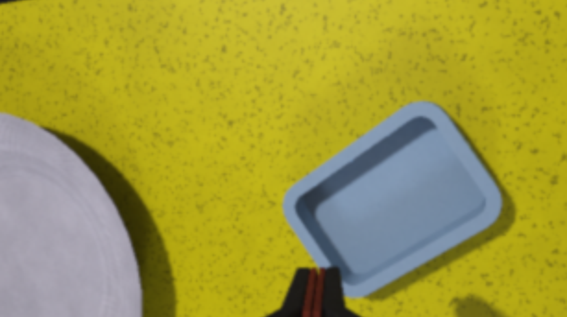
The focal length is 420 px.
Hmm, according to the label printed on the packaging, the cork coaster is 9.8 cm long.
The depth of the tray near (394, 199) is 25.5 cm.
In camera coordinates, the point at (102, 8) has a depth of 32.7 cm.
